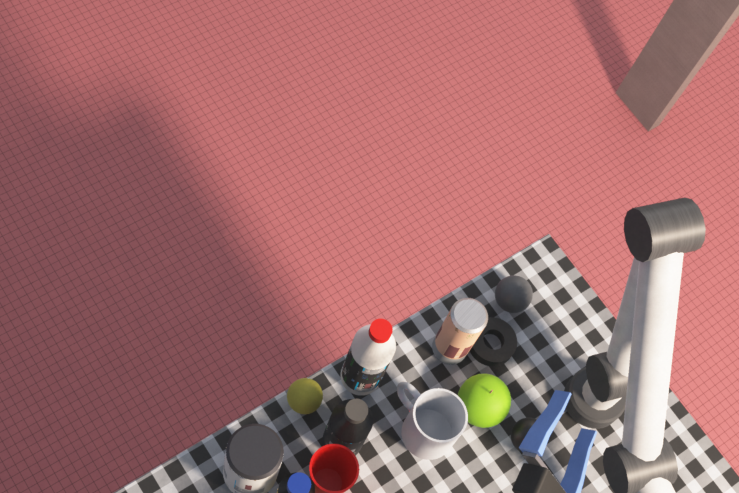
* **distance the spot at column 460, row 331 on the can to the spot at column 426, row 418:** 0.5 feet
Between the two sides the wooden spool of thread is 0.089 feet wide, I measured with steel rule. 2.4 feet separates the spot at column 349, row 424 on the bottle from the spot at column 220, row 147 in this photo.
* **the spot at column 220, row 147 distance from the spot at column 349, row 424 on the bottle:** 2.4 feet
